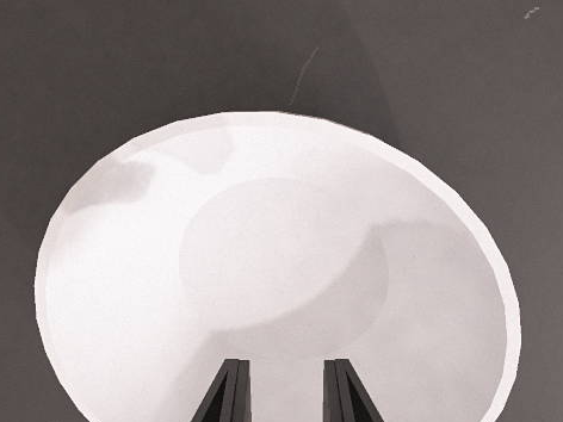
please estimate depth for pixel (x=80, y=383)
0.153m
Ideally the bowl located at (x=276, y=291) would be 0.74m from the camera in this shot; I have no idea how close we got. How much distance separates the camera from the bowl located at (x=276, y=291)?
0.169m
